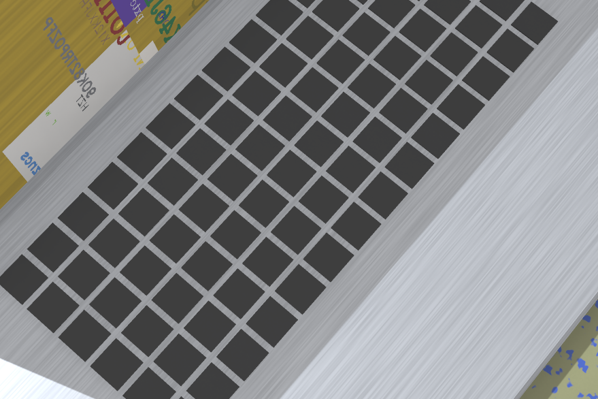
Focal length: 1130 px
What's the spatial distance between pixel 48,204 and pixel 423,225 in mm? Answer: It comes to 168 mm.
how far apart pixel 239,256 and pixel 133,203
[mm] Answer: I get 54 mm.
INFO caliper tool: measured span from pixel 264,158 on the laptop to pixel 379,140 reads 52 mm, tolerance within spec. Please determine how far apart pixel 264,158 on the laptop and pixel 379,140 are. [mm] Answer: 52 mm
